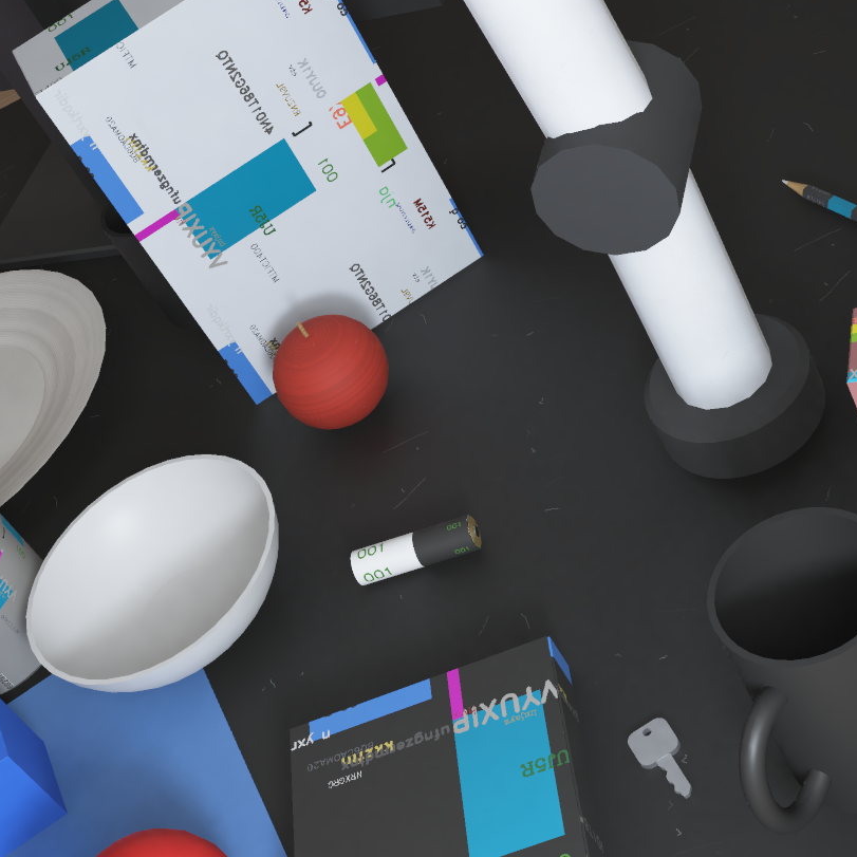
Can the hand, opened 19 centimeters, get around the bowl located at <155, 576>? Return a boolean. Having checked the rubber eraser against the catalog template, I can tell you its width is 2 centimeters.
True.
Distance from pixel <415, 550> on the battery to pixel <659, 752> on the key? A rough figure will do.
About 18 centimeters.
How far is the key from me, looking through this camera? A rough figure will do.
About 78 centimeters.
